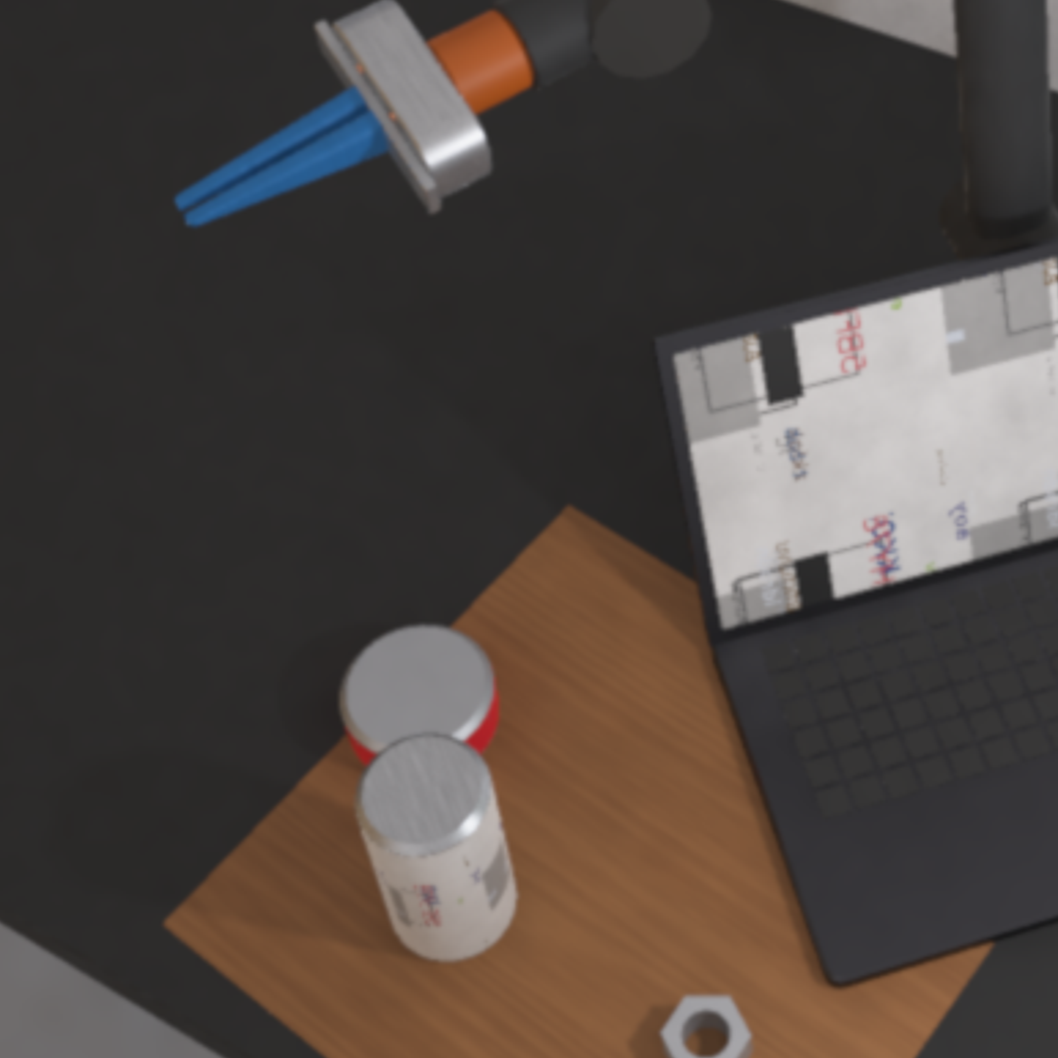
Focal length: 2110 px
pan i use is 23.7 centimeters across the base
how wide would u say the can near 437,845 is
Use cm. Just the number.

6.3

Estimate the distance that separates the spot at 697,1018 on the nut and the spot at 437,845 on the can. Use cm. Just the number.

16.5

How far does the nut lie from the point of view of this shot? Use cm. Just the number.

104.9

